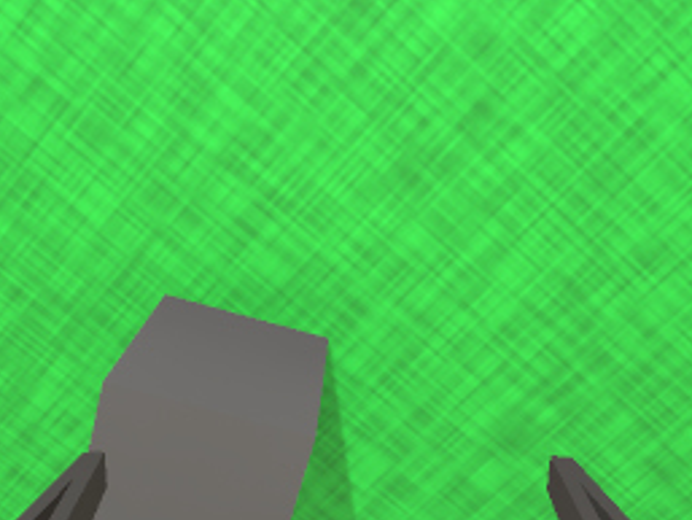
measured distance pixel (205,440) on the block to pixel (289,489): 1 in.
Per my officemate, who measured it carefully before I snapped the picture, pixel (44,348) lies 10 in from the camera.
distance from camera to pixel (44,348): 10 in.
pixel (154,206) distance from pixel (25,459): 4 in.
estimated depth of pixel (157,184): 9 in.
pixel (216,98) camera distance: 9 in.
